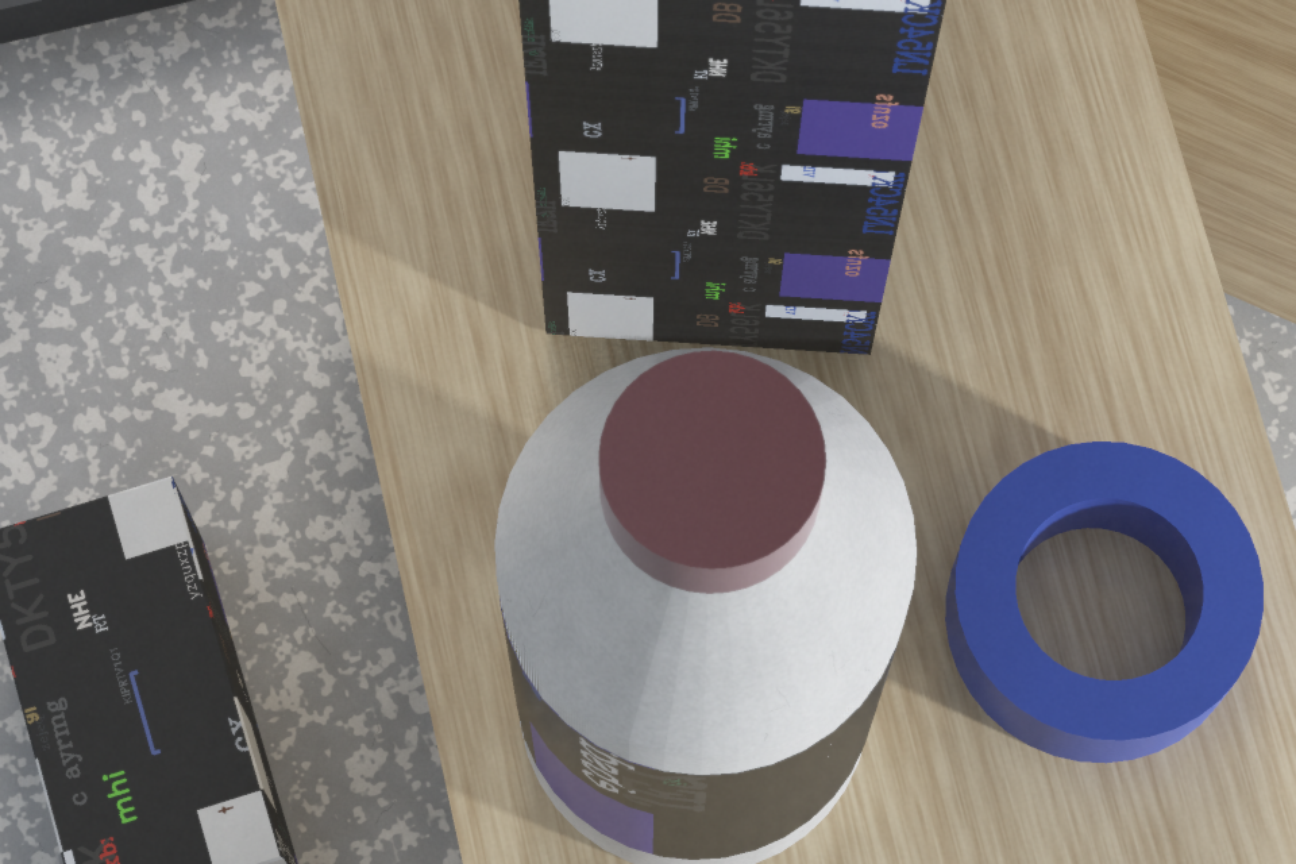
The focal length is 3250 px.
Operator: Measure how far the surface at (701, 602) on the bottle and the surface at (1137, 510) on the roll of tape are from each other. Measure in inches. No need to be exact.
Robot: About 6 in apart.
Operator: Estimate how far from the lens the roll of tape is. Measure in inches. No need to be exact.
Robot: About 22 in from the camera.
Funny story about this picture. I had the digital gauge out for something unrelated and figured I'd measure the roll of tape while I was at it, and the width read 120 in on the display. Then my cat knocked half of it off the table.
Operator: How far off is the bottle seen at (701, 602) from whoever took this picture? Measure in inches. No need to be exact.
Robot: 17 in, roughly.
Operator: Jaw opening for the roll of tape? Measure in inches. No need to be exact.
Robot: I think there's been a mix-up: it looks like 2 in, not 120 in.
